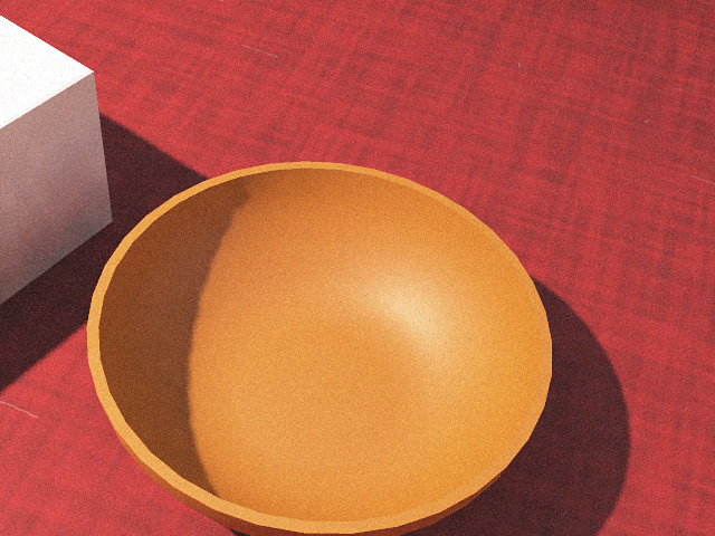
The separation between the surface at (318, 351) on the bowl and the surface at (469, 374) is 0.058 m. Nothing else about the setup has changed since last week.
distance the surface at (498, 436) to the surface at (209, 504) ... 0.103 m
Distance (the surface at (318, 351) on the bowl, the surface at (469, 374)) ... 0.058 m
